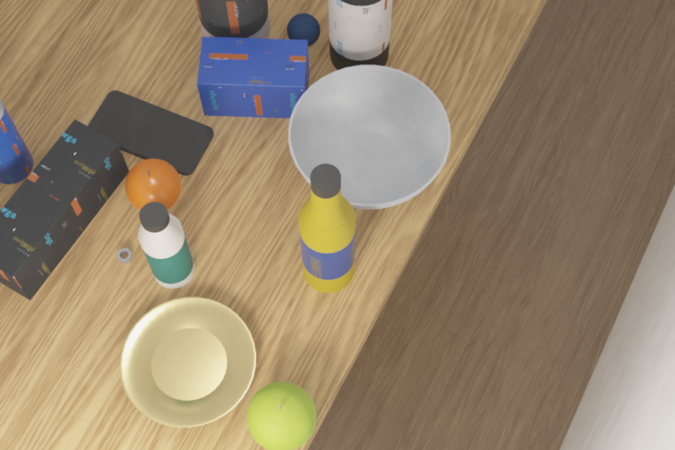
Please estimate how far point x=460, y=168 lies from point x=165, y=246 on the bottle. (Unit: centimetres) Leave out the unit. 101.7
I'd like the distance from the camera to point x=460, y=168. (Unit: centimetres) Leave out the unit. 205
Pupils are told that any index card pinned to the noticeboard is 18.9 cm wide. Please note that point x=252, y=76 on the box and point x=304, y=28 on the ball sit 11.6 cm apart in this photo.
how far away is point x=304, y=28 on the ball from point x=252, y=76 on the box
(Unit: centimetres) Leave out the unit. 11.6
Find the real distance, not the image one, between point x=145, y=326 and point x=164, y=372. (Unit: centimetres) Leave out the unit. 5.6
